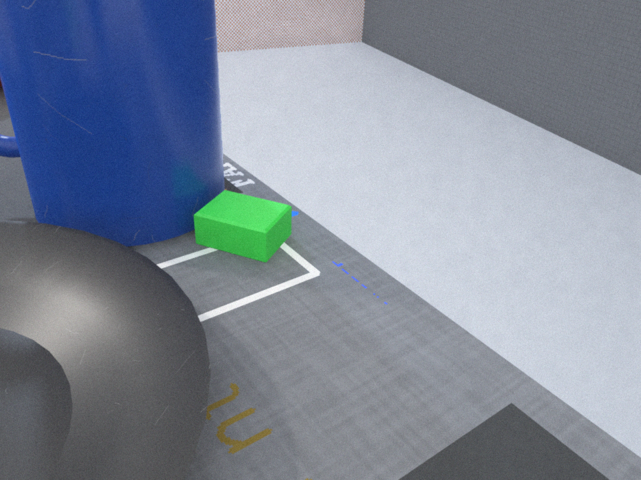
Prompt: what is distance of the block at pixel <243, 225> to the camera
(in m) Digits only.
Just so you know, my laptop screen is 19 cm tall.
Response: 0.24

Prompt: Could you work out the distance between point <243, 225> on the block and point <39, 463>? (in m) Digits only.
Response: 0.117

